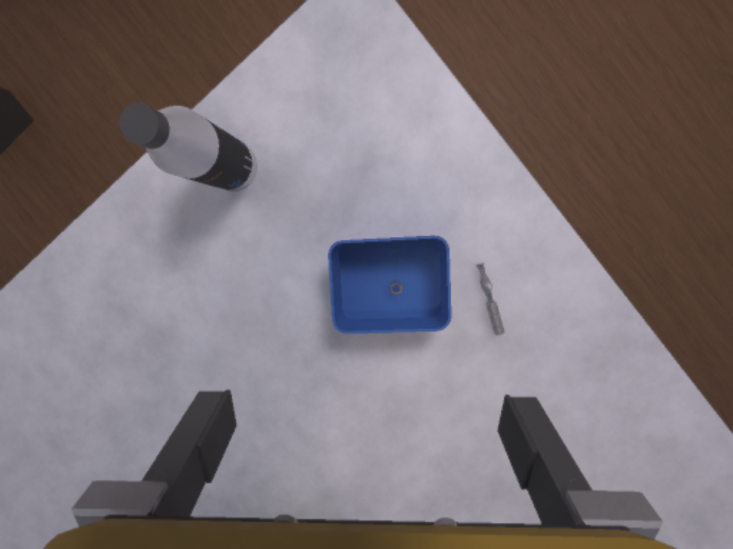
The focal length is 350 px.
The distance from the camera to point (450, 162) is 0.389 m.
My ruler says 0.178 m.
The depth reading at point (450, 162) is 0.178 m.
